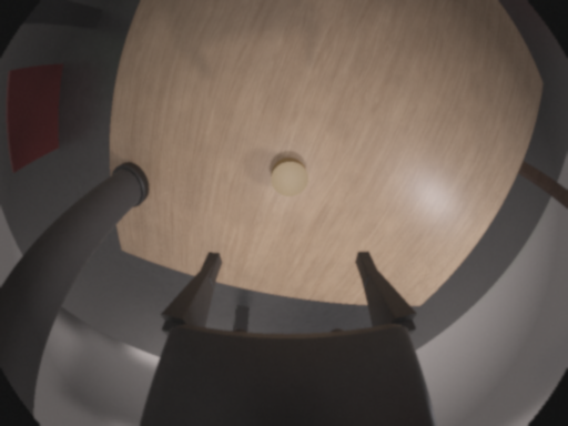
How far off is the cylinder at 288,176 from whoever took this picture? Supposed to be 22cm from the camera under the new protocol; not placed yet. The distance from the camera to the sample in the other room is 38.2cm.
About 30cm

